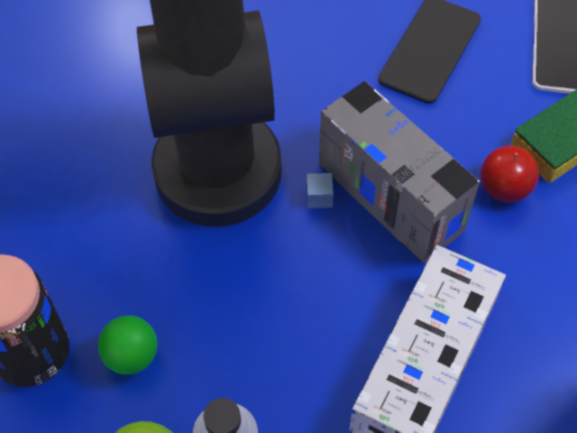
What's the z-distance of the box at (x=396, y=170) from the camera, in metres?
0.969 m
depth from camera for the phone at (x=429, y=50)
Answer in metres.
1.166 m
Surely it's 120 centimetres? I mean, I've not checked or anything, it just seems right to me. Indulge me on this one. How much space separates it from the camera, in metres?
1.166 m
